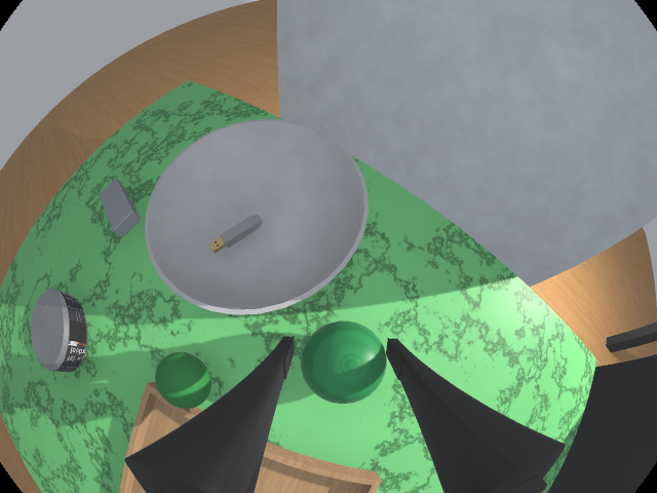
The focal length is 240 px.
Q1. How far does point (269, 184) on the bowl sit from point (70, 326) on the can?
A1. around 24.6 centimeters

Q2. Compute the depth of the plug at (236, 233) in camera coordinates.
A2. around 19 centimeters

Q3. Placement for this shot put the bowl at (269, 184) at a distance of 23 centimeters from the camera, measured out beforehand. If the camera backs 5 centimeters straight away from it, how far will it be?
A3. 28 centimeters

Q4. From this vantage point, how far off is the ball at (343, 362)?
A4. around 12.6 centimeters

